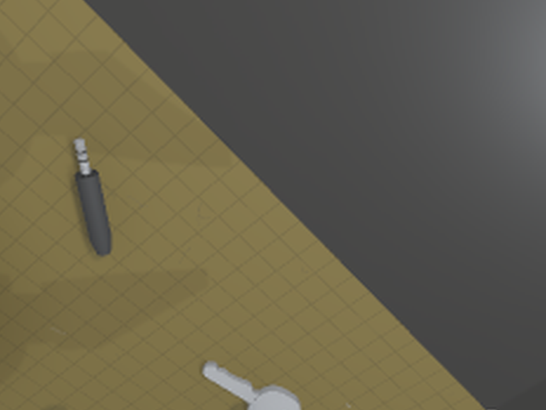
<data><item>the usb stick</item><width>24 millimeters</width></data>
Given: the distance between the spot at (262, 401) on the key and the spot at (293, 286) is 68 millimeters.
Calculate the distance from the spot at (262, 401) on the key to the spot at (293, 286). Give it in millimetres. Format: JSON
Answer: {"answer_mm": 68}
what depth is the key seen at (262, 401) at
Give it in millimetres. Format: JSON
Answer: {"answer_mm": 281}
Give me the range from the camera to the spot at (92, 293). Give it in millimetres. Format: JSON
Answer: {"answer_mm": 256}
